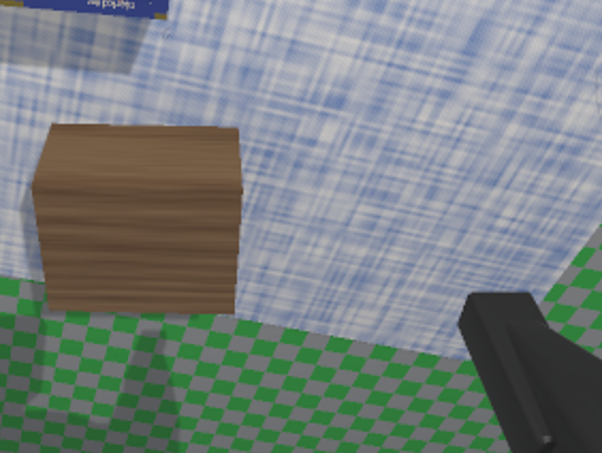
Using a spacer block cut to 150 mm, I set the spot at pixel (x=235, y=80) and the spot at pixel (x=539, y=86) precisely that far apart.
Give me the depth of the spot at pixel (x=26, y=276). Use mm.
414
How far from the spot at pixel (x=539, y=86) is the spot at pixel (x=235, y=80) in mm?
150
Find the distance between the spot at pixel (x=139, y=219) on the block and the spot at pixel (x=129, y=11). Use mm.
106
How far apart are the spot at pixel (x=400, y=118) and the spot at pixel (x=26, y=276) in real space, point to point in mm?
238
